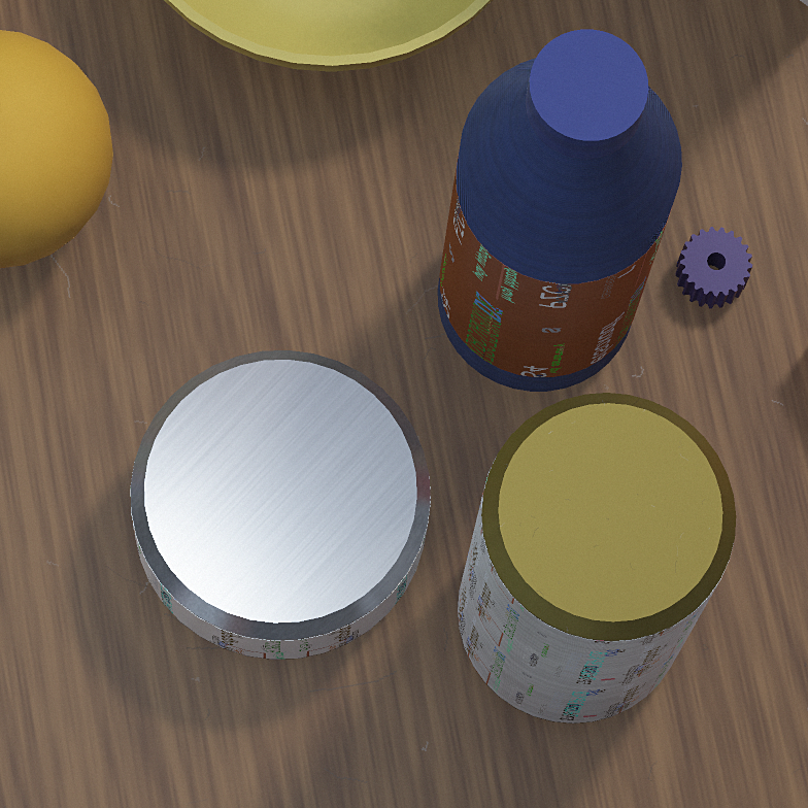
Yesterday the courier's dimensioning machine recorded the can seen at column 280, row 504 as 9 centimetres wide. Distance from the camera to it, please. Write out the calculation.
Physical size = 9.0 cm (from the question)
Edges: (131, 505), (429, 505)
Size in pixels = 429 − 131 = 298 px
Focal length ≈ 3340 px
Distance from the camera = focal length × physical size ÷ size in pixels = 3340 × 9.0 ÷ 298 = 100.9 cm
